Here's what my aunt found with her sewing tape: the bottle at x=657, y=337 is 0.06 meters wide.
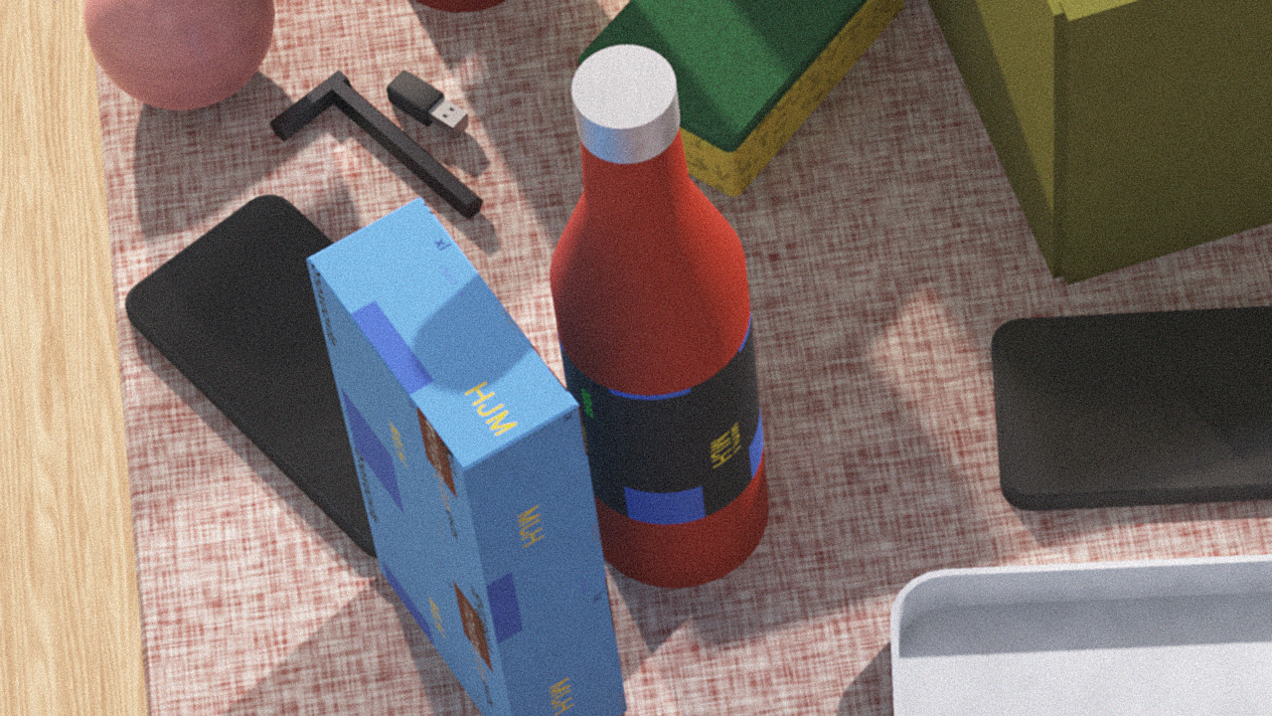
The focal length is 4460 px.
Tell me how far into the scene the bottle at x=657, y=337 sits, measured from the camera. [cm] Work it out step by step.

Real size ≈ 6.0 cm (your figure)
Edges: (558, 331), (749, 301)
Apparent size = sqrt((749 - 558)^2 + (331 - 301)^2) = 193 px
Depth = focal length * real size / apparent size = 4460 * 6.0 / 193 = 138.7 cm
